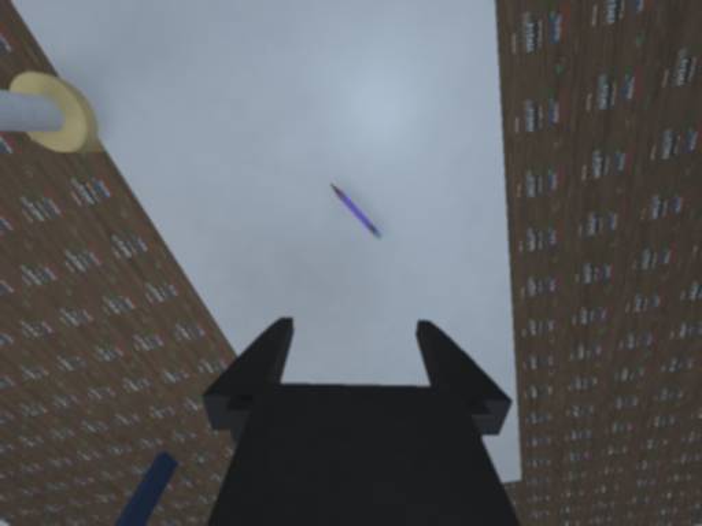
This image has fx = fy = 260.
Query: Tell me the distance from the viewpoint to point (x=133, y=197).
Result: 133 cm
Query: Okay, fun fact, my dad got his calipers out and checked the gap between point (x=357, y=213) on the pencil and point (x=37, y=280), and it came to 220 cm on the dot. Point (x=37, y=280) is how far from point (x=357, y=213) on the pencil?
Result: 220 cm
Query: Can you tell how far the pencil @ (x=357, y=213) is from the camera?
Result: 40.1 cm
